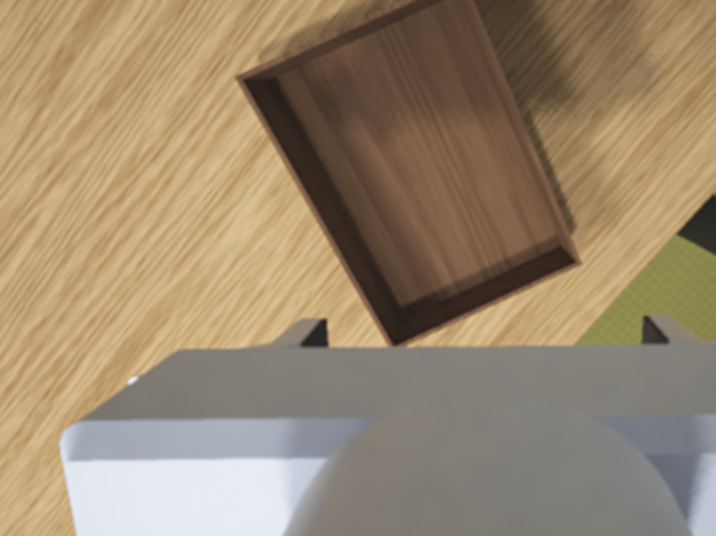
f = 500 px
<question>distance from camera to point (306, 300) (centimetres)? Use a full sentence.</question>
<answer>Point (306, 300) has a depth from the camera of 32.3 centimeters.</answer>
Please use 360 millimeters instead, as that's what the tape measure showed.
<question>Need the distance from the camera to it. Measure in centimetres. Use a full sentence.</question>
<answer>The z-distance from the camera to point (306, 300) is 36 centimeters.</answer>
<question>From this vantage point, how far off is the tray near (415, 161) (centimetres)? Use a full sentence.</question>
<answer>Seen from the camera, the tray near (415, 161) lies at a depth of 31.6 centimeters.</answer>
